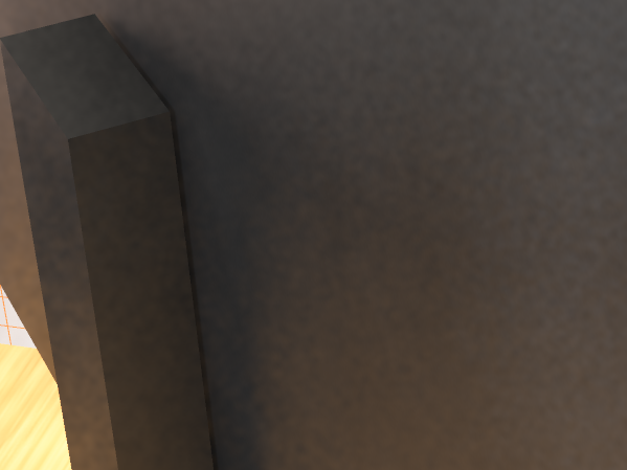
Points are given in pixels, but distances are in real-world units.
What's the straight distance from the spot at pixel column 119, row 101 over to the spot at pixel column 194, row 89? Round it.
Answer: Close to 3 centimetres.
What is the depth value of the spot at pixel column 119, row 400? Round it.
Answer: About 58 centimetres from the camera.
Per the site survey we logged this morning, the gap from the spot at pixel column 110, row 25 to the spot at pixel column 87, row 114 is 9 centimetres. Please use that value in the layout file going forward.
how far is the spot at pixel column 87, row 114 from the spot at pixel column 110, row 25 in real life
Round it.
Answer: That's given as 9 centimetres.
